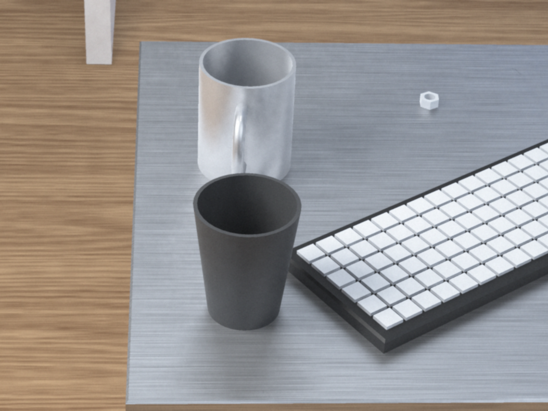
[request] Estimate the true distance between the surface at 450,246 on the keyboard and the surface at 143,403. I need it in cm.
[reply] 28.9
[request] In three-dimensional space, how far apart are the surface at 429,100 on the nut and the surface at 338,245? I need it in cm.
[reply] 24.9
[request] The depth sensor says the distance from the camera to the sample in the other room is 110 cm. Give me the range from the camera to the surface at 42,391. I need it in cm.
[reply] 207.7
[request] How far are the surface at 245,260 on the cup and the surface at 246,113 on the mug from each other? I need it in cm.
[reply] 17.8
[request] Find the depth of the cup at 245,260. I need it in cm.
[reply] 115.6
